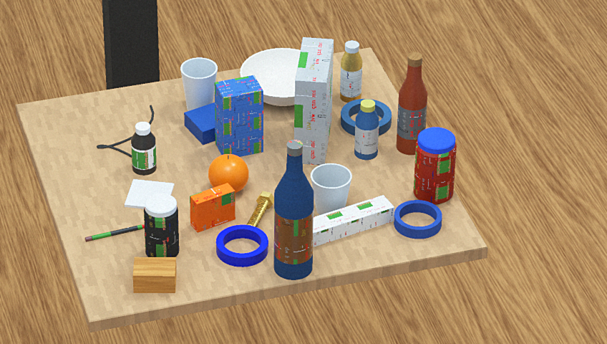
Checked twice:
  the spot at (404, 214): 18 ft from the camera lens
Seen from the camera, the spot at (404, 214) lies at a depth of 18 ft.
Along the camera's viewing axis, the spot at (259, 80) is 19 ft out.
